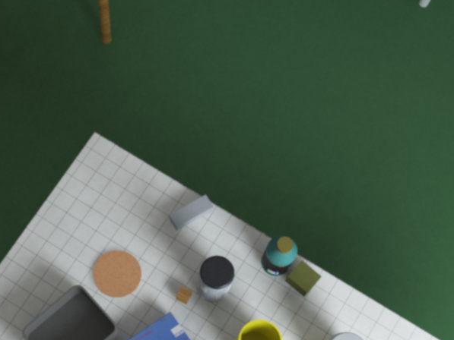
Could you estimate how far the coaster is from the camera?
1.71 m
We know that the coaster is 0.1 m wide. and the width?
0.1 m
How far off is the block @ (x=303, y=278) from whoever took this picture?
1.74 m
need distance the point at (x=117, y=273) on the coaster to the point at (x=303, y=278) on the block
0.38 m
